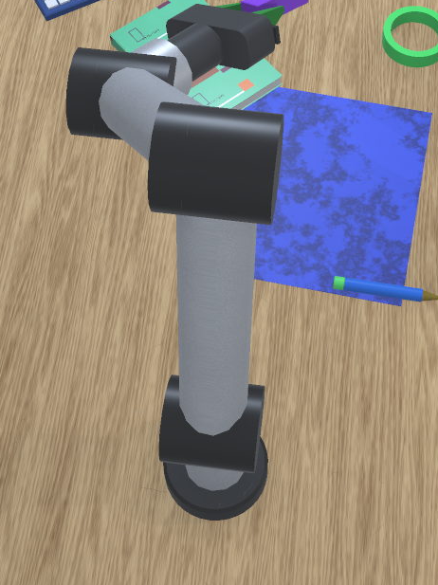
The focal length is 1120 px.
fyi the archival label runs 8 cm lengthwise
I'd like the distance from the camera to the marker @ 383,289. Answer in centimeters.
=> It's 143 cm away.
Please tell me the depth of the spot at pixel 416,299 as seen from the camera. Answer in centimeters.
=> 142 cm.
